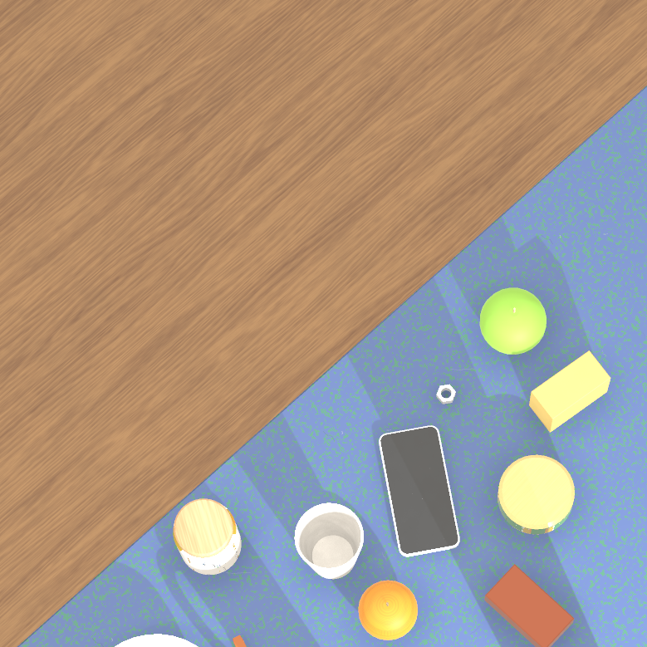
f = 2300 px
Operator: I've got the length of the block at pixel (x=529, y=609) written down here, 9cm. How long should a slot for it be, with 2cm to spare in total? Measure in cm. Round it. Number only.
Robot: 11
